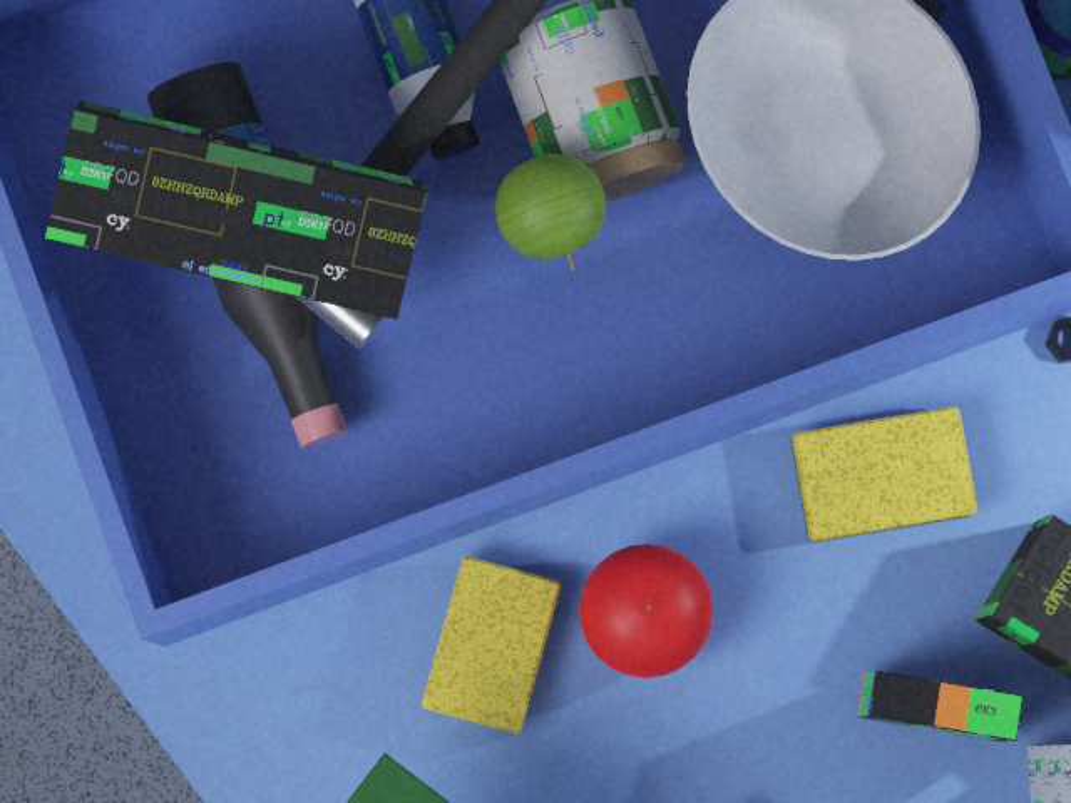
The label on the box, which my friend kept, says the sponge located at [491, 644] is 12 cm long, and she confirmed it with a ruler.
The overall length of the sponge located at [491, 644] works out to 12 cm.
